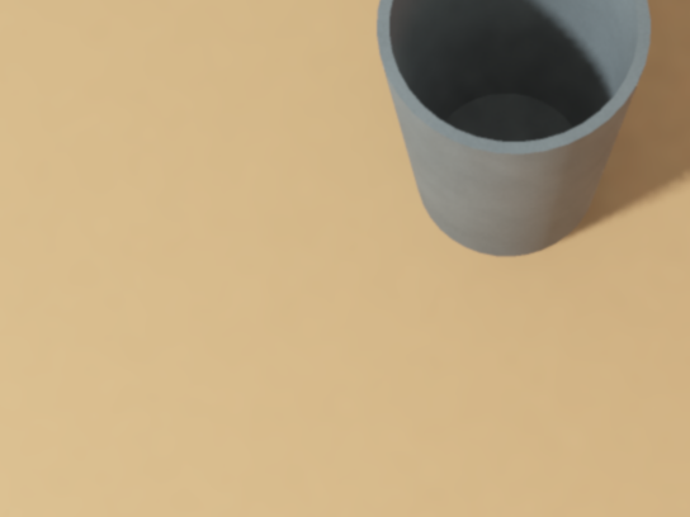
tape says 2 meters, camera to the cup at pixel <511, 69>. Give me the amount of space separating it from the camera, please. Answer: 2 meters
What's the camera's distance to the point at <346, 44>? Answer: Roughly 2 meters
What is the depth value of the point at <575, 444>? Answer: Roughly 2 meters
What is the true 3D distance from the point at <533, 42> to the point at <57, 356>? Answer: Roughly 0.2 meters
